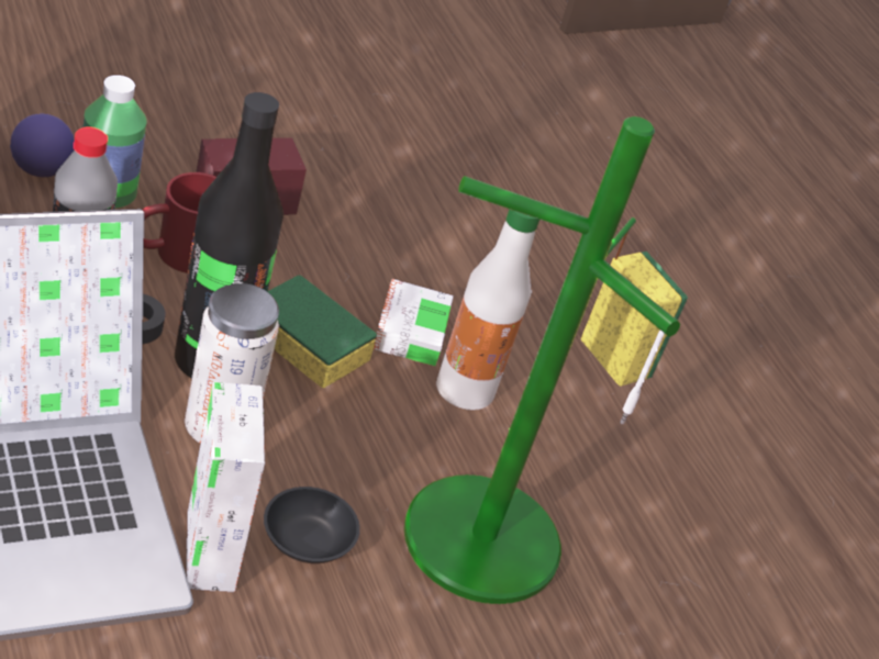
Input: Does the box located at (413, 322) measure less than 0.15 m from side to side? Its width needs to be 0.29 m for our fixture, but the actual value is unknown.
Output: yes
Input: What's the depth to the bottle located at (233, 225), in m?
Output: around 1.37 m
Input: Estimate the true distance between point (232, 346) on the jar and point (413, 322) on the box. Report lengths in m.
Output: around 0.29 m
